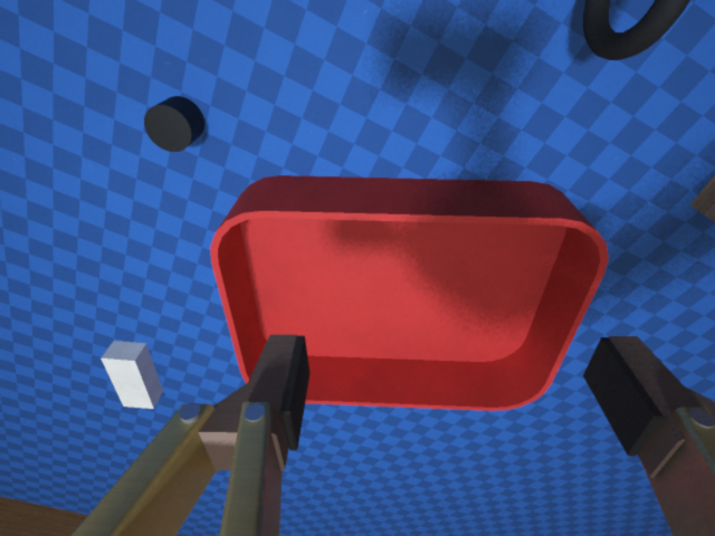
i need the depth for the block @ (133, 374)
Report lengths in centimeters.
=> Close to 35.4 centimeters.
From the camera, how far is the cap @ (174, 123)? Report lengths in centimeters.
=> Close to 21.7 centimeters.
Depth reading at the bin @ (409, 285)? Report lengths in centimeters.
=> 30.2 centimeters or so.
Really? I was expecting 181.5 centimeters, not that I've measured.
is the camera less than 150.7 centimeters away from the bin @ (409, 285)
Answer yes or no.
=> yes
